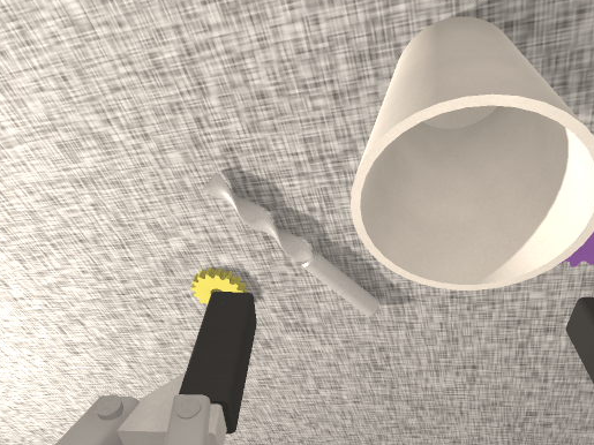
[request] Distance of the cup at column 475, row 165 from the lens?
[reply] 8 inches.
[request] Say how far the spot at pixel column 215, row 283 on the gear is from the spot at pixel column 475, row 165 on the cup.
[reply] 7 inches.
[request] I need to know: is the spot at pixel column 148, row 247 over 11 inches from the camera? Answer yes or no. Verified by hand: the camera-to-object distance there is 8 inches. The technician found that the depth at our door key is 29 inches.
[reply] No.
